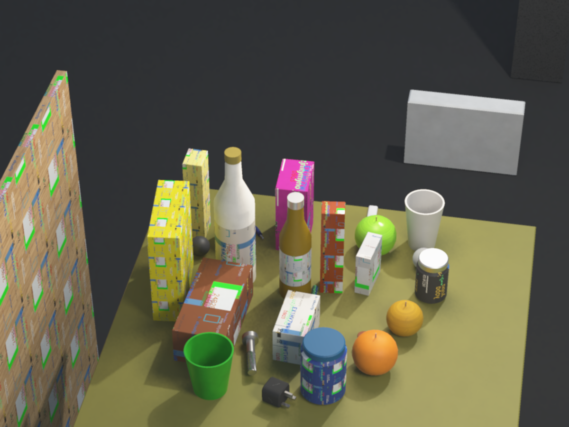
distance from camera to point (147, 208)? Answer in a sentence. Point (147, 208) is at a depth of 4.29m.
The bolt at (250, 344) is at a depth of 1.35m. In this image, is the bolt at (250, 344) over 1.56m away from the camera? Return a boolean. False
